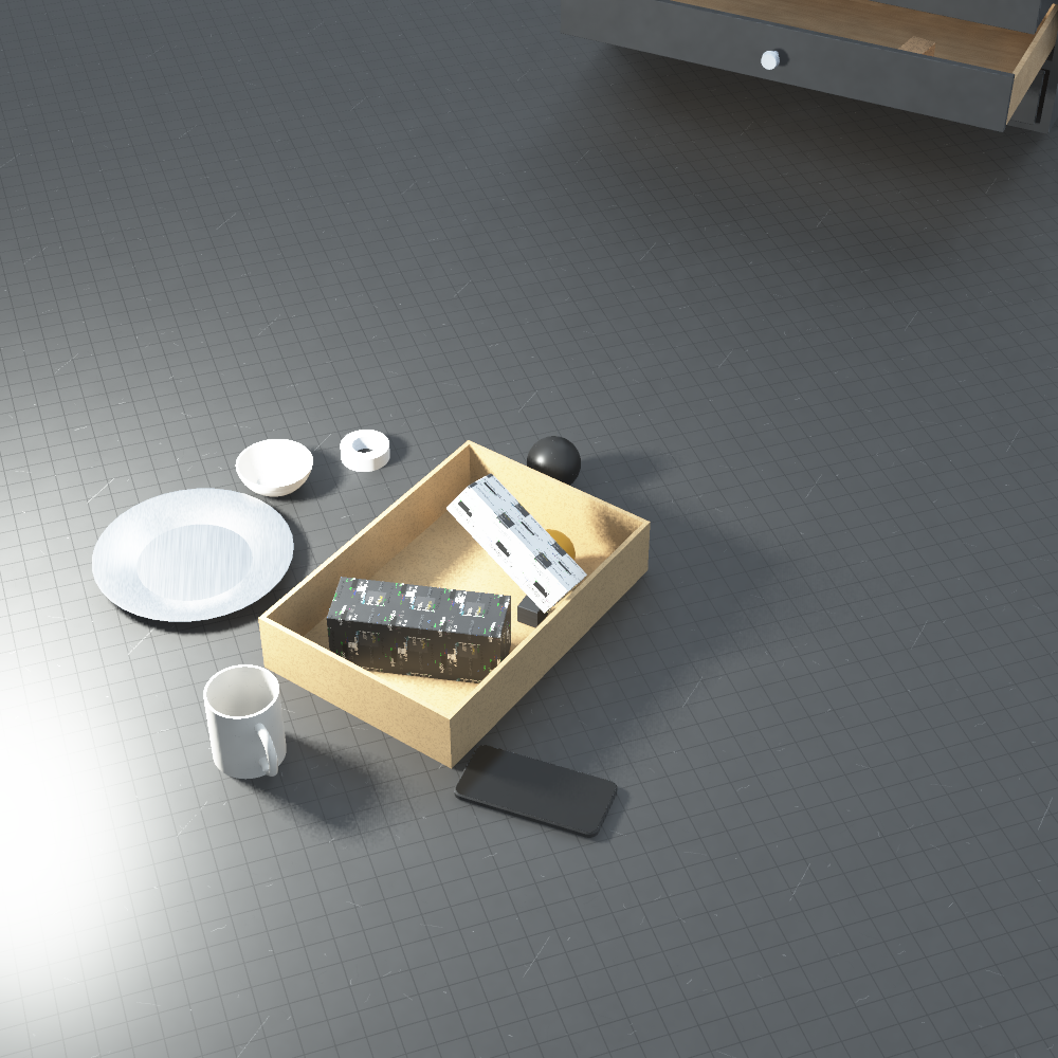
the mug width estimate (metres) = 0.07
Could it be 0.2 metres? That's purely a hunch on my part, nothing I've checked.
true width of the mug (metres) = 0.07
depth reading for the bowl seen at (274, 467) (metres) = 2.41
